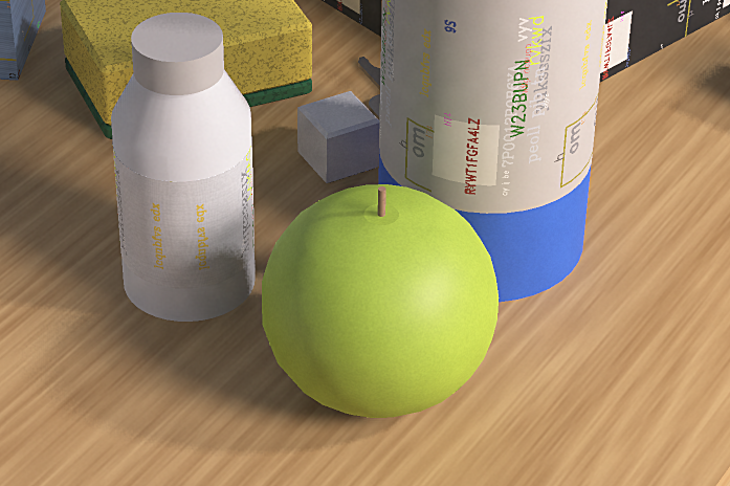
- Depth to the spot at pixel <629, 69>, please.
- Around 86.6 centimetres
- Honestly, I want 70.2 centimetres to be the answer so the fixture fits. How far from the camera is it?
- Around 86.6 centimetres
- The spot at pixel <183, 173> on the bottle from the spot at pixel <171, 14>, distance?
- Around 5.4 centimetres
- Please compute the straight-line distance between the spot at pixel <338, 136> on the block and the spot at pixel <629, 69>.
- Around 14.5 centimetres
